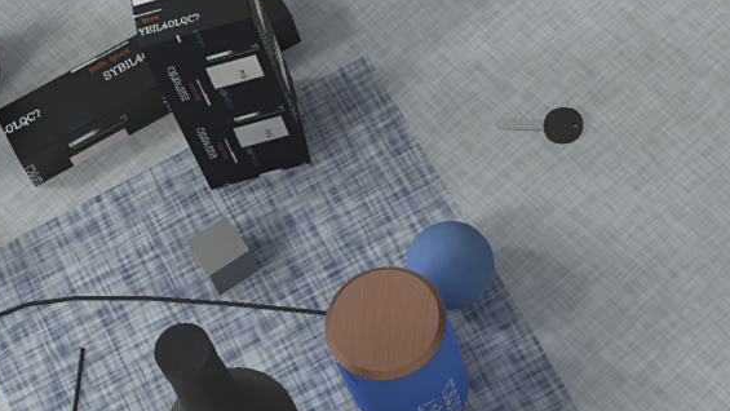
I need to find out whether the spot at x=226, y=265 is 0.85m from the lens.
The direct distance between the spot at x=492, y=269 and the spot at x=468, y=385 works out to 0.08m.
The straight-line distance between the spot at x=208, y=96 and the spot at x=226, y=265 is 0.12m.
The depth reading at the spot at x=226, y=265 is 1.55m.
